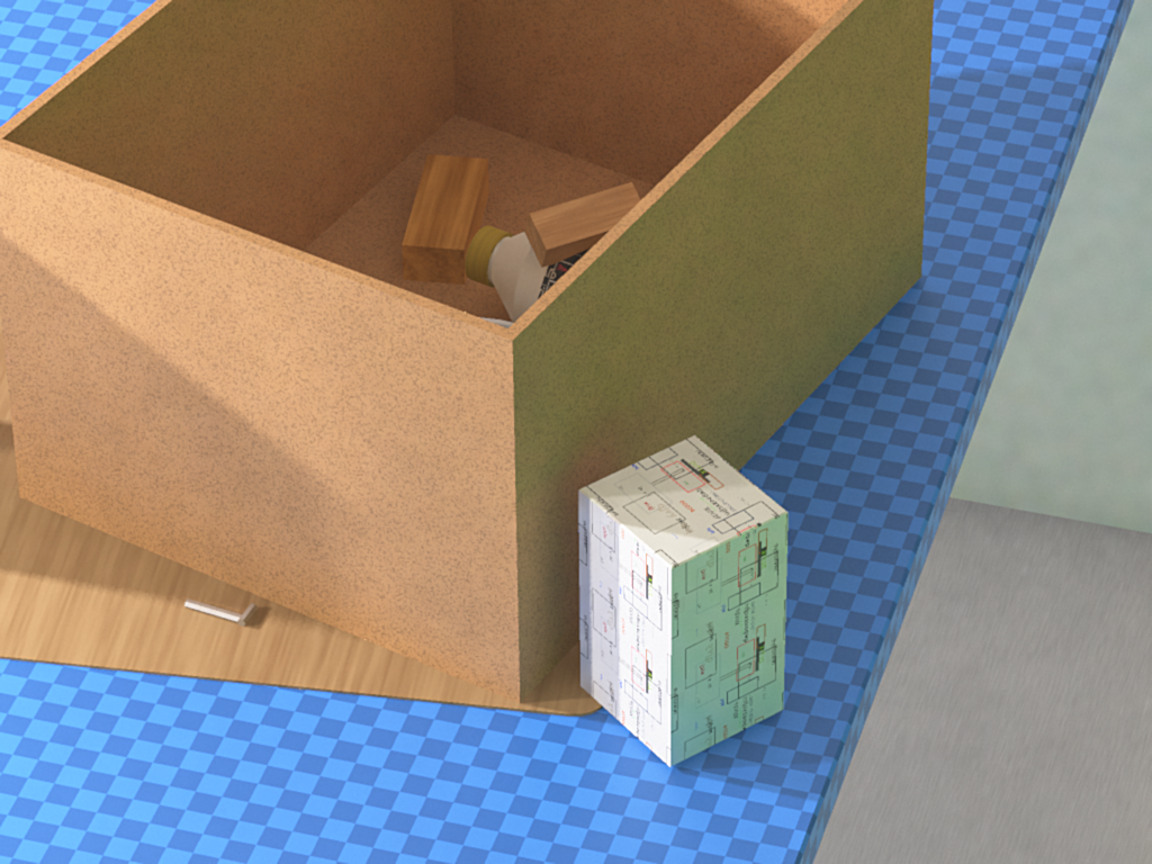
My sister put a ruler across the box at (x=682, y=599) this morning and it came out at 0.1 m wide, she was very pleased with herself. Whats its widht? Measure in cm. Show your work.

Actual span = 10.0 cm (given)
Answer: 10.0 cm
